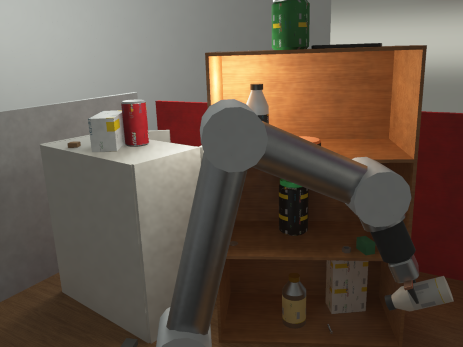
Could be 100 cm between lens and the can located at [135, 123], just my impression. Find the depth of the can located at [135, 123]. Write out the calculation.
Real size ≈ 6.4 cm
Edges: (123, 124), (147, 122)
Apparent size = √((147 − 123)² + (124 − 122)²) = 24 px
Focal length ≈ 450 px
Distance = focal length × real size ÷ apparent size = 450 × 6.4 ÷ 24 = 120.0 cm
